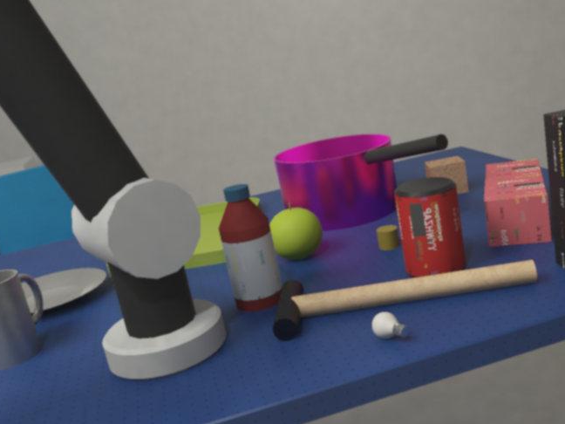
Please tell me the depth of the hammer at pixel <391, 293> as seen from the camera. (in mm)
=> Roughly 725 mm
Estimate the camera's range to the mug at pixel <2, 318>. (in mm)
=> Roughly 774 mm
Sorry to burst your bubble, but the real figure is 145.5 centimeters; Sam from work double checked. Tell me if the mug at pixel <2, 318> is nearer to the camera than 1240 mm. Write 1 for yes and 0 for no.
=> 0
